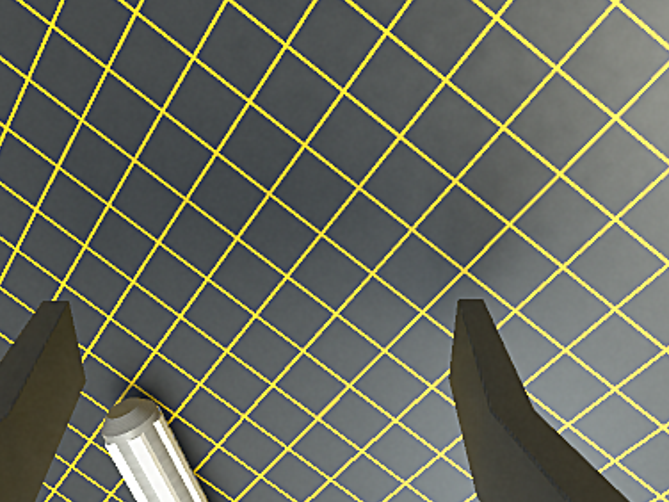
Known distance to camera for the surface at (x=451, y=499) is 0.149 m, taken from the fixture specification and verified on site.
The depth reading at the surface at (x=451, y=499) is 0.149 m.
